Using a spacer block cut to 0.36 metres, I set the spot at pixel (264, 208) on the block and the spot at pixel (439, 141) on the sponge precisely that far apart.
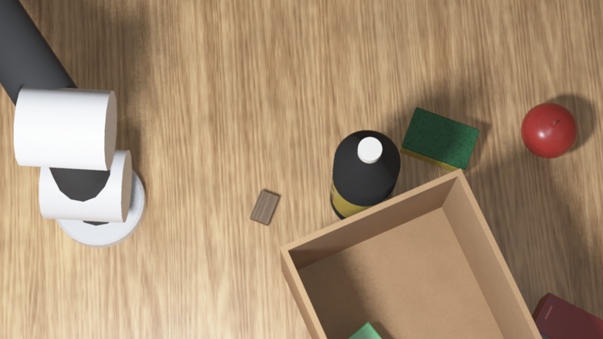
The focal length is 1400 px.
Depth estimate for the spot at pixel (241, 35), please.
about 2.78 metres
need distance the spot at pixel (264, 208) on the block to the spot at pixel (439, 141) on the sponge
0.36 metres
